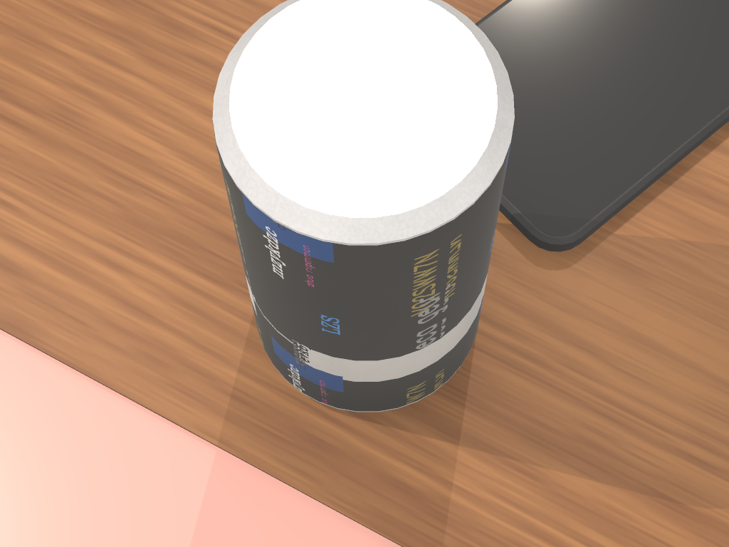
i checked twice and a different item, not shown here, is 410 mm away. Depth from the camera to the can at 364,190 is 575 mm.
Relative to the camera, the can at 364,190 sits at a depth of 575 mm.
